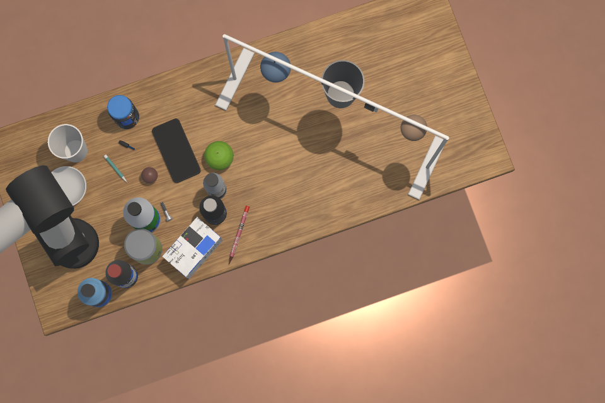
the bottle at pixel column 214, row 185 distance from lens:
2.4 m
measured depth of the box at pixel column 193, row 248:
2.4 m
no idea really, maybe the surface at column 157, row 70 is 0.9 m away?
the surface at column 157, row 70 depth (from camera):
3.5 m
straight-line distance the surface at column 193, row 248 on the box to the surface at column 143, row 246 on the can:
0.1 m
